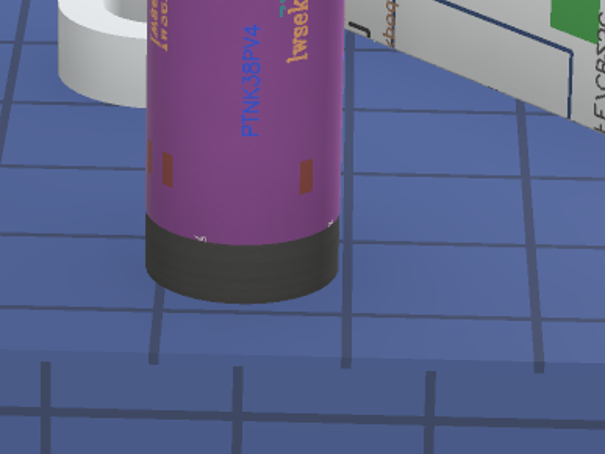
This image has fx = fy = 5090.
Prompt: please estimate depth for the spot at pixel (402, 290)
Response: The spot at pixel (402, 290) sits 120 cm from the camera.

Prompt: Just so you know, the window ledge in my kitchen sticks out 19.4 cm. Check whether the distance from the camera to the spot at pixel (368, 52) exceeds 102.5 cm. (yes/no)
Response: yes

